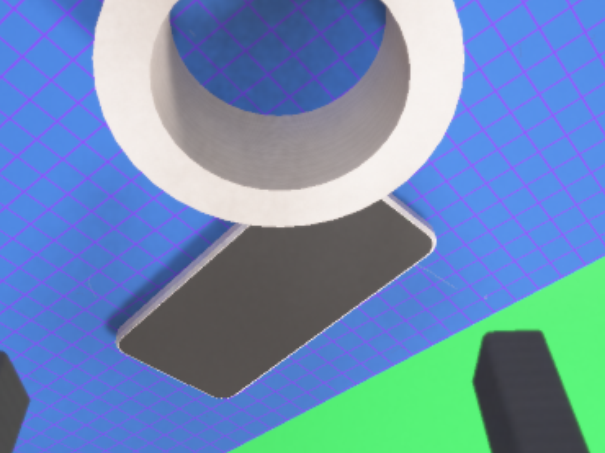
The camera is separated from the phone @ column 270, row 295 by 30.2 cm.
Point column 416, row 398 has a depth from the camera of 148 cm.
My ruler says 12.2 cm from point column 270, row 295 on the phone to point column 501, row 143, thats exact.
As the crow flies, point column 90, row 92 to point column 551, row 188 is 19.3 cm.
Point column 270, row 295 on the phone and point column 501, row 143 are 12.2 cm apart.
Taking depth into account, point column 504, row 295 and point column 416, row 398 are 121.6 cm apart.
